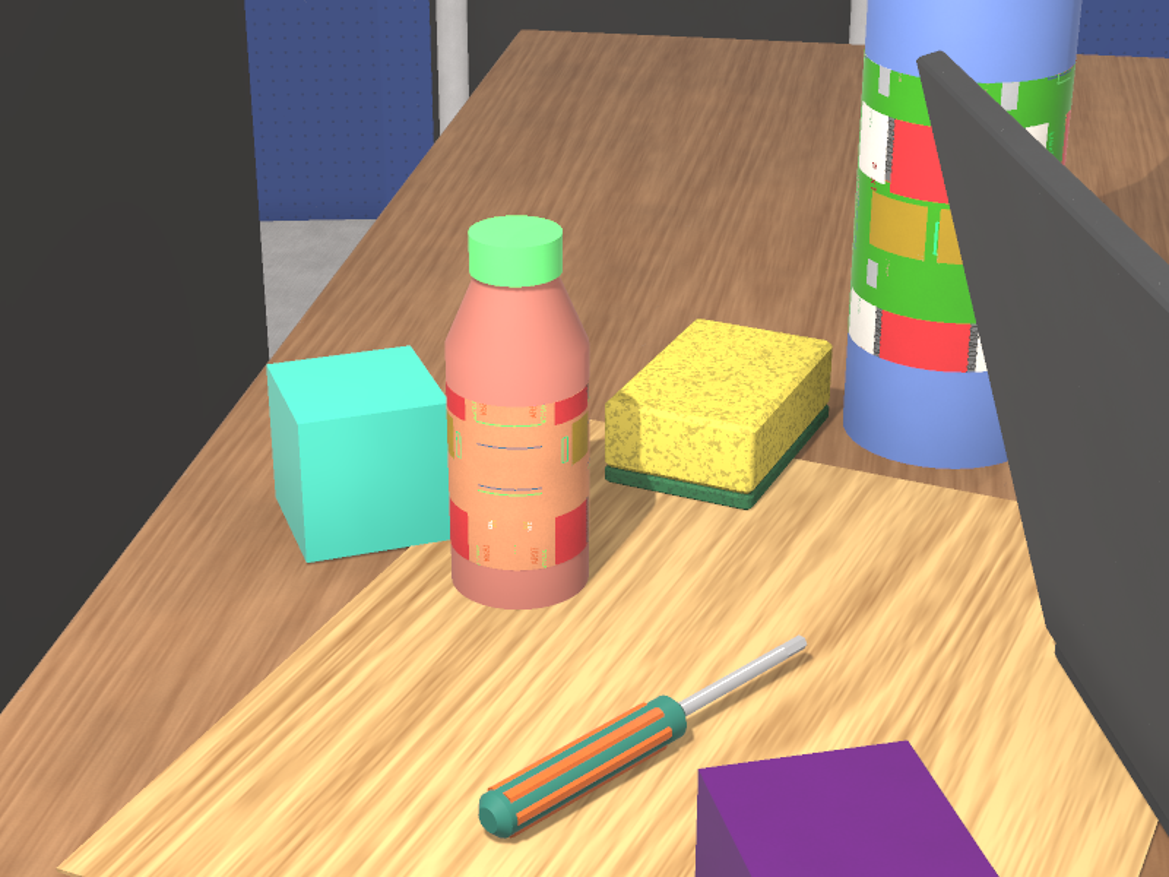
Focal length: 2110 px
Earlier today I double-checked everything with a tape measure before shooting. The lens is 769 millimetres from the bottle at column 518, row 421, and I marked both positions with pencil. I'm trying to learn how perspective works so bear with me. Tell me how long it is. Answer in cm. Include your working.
Distance = 76.9 cm (from the question)
Edge pixels: (516, 215), (516, 608)
Span in pixels = 608 - 215 = 393 px
Physical span = distance · span in pixels / focal length = 76.9 · 393 / 2110 = 14.3 cm
